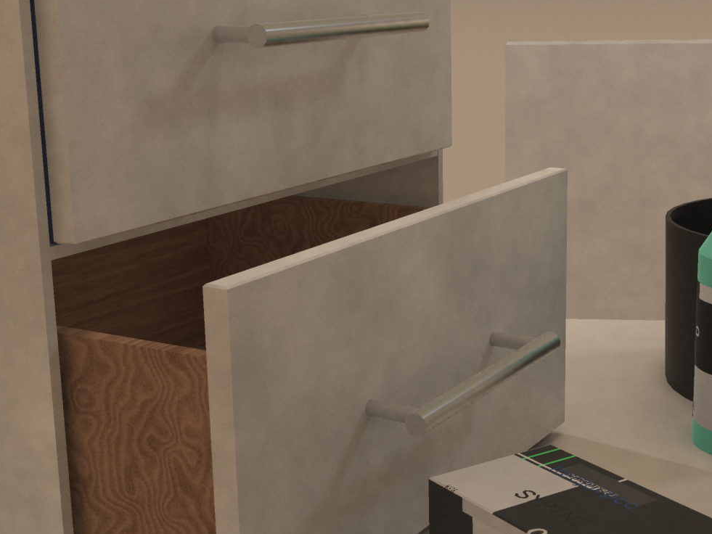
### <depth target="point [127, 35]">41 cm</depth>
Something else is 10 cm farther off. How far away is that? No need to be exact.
51 cm.

